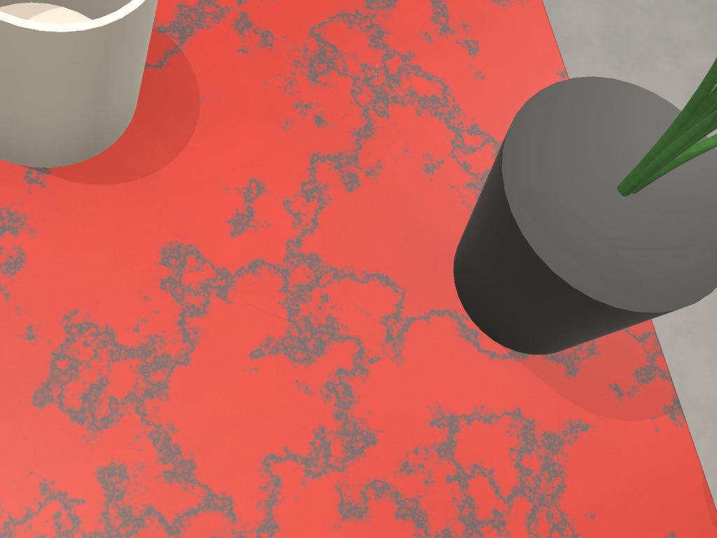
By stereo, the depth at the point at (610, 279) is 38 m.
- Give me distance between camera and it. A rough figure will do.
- That 38 m doesn't fit this picture. I'd estimate 38 centimetres.
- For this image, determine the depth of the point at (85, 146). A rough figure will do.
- 43 centimetres.
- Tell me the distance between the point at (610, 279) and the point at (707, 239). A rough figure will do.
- 5 centimetres.
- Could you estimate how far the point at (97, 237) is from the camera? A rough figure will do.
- 43 centimetres.
